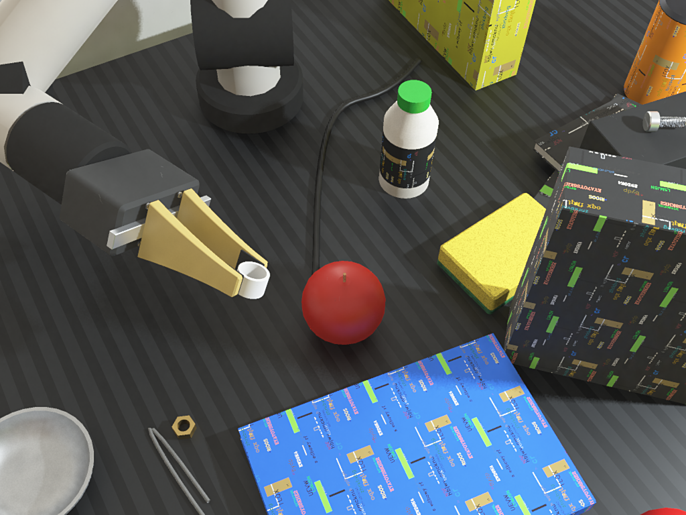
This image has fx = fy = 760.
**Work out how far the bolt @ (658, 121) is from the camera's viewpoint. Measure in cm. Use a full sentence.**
Relative to the camera, the bolt @ (658, 121) sits at a depth of 69.7 cm.

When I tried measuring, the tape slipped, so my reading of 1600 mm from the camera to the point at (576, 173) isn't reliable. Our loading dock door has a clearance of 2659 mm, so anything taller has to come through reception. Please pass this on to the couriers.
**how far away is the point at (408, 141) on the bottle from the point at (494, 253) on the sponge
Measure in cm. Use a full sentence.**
In the real scene, the point at (494, 253) on the sponge and the point at (408, 141) on the bottle are separated by 12.8 cm, point to point.

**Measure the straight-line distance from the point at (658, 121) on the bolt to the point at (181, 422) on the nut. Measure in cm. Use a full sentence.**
Between the point at (658, 121) on the bolt and the point at (181, 422) on the nut, the distance is 50 cm.

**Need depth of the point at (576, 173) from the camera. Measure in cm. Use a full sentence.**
In camera coordinates, the point at (576, 173) has a depth of 50.5 cm.

